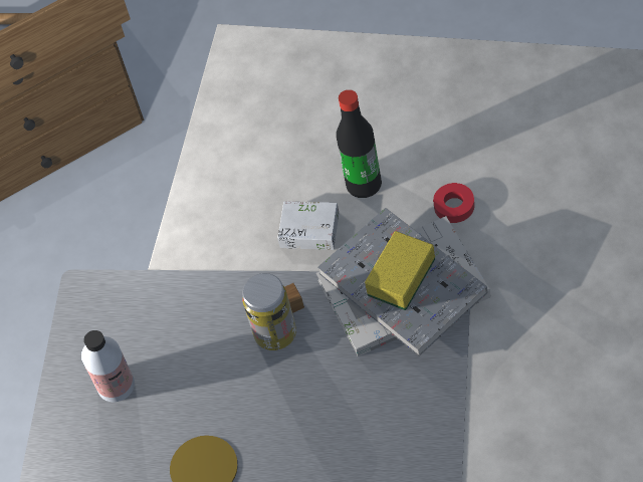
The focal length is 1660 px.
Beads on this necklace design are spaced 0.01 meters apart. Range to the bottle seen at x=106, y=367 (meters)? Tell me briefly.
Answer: About 2.5 meters from the camera.
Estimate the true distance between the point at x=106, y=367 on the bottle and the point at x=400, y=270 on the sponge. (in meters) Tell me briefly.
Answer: About 0.47 meters apart.
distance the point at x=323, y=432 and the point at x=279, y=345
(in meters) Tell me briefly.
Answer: Around 0.16 meters.
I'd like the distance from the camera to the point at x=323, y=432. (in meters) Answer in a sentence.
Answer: It's about 2.51 meters away.
